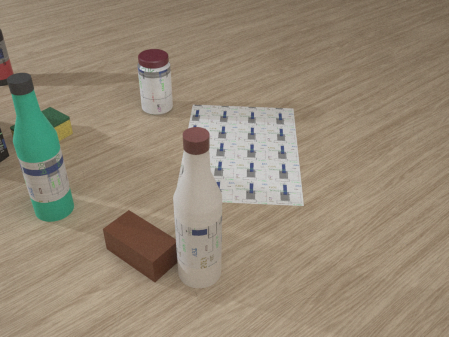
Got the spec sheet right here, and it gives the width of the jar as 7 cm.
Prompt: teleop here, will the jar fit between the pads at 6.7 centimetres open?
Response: no

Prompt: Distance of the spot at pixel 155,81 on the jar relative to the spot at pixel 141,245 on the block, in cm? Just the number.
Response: 43.6

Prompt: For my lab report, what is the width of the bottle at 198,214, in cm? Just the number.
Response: 6.5

